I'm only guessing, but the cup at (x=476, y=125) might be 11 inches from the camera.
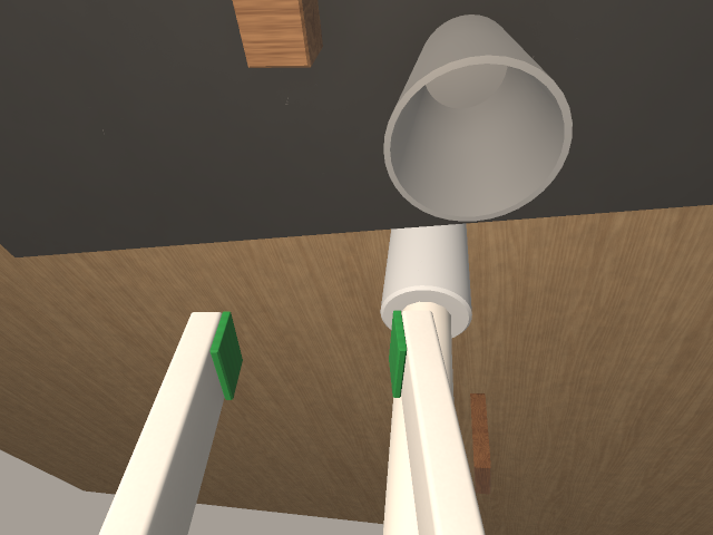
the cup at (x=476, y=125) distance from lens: 10 inches
